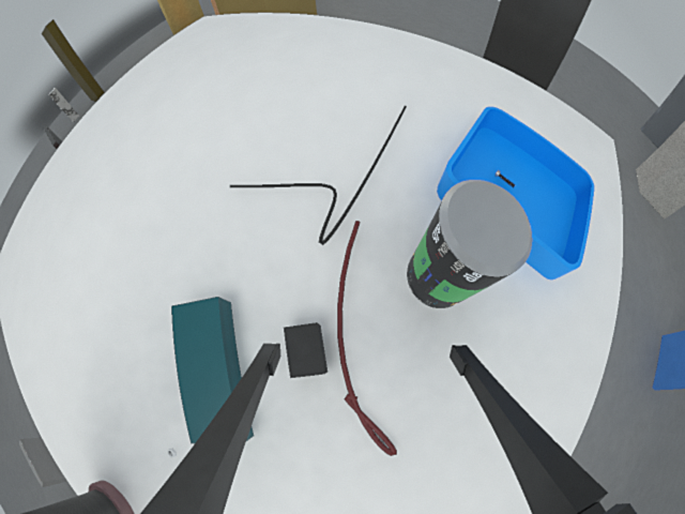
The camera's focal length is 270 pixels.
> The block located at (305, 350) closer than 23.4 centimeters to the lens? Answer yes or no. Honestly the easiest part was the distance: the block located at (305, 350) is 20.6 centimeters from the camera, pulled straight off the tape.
Yes.
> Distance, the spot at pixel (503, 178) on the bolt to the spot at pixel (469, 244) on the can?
20.1 centimeters.
